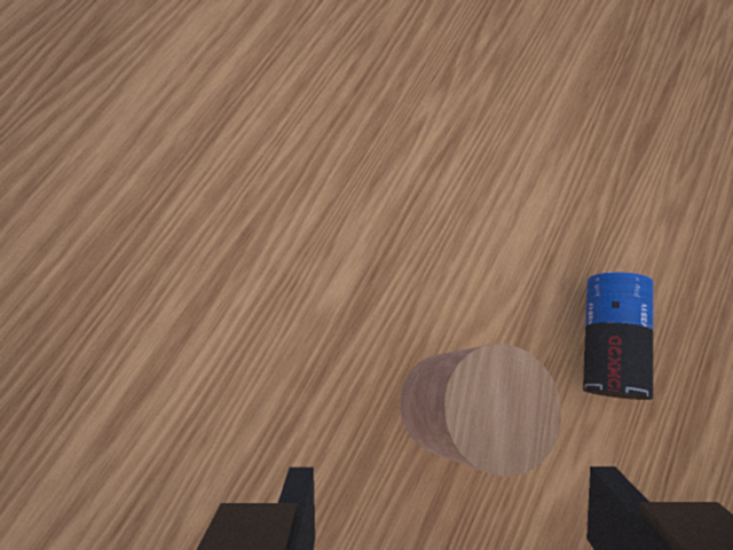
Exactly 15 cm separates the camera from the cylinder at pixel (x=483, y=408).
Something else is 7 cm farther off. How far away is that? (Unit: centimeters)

22 cm

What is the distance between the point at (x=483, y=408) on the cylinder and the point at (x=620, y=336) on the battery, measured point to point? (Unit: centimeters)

about 8.2 cm

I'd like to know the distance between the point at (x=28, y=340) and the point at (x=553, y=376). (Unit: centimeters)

about 20.7 cm

